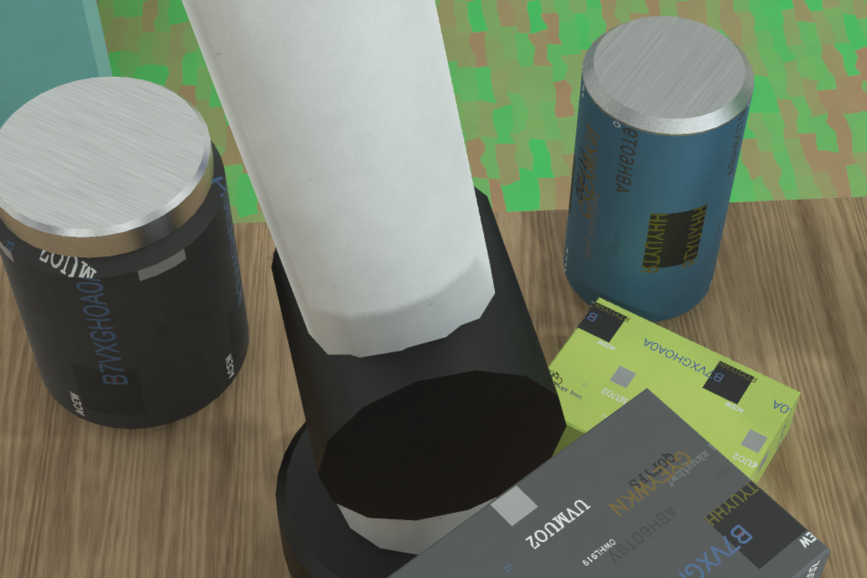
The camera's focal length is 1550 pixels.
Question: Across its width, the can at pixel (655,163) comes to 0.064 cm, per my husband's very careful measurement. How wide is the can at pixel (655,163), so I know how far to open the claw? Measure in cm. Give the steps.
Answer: 0.064 cm can't be right, so I'll go by the picture.
Depth ≈ 61.6 cm
Endpoints: (575, 150), (733, 184)
Size in pixels = √((733 - 575)² + (184 - 150)²) = 162 px
Real size = depth · size in pixels / focal length = 61.6 · 162 / 1550 = 6.4 cm
